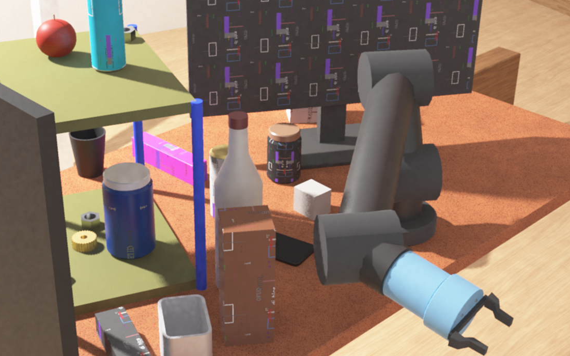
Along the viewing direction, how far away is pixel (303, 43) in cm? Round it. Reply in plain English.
Measured from the camera, pixel (303, 43) is 189 cm away.
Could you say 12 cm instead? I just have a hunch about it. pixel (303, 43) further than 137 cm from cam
Yes.
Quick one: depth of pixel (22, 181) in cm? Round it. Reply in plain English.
The distance from the camera to pixel (22, 181) is 98 cm.
